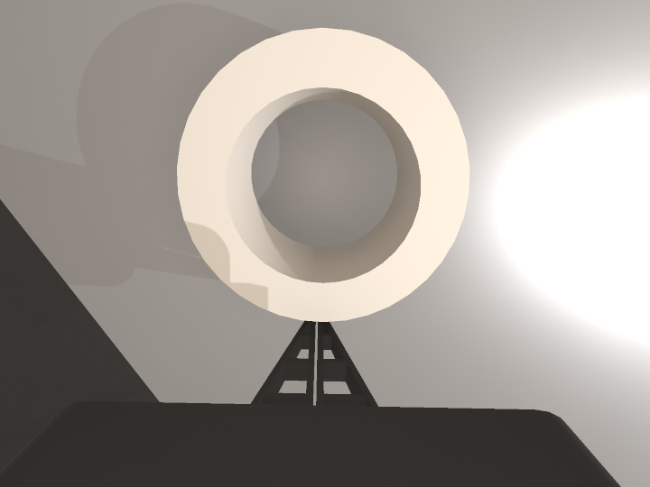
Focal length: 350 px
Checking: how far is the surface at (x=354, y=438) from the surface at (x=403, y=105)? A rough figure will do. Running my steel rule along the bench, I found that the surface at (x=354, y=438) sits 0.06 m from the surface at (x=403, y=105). 0.06 m
